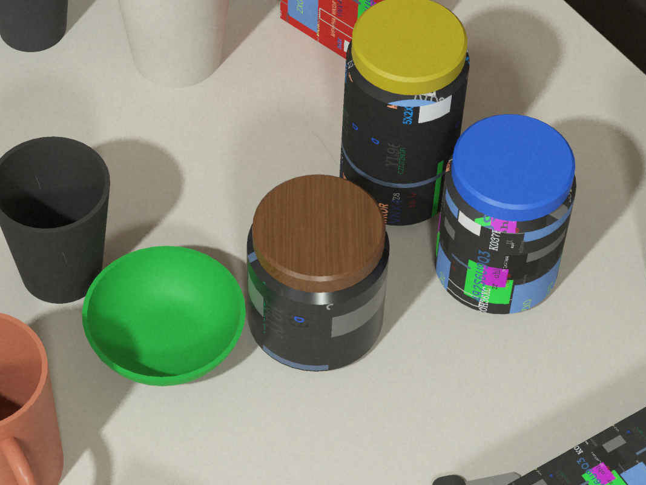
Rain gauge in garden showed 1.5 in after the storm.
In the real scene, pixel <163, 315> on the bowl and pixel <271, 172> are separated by 5.2 in, point to point.
